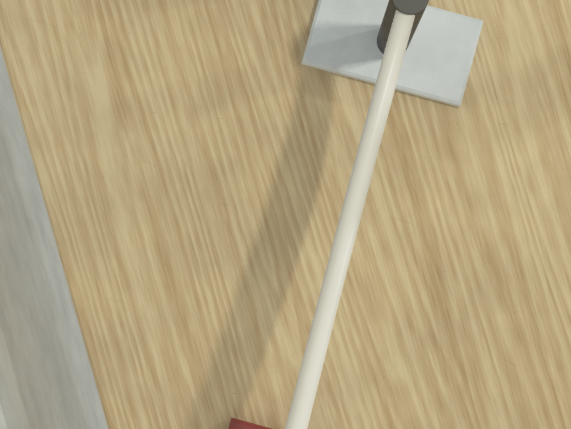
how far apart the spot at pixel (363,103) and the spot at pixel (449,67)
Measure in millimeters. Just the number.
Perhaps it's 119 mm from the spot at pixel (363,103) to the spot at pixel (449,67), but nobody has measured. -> 64
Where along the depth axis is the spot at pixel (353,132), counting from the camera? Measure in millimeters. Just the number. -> 1462
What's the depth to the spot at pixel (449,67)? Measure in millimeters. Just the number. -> 1449
